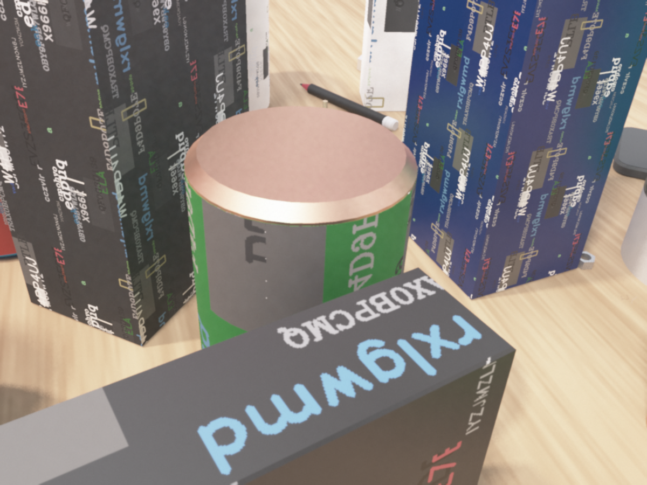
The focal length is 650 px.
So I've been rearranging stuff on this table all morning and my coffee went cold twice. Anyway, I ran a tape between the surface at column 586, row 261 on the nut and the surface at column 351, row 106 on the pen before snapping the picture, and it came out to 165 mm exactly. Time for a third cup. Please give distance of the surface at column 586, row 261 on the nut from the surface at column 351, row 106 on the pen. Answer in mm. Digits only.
165
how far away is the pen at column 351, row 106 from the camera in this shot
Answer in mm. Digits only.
366
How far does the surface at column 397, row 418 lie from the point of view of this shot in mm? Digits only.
106
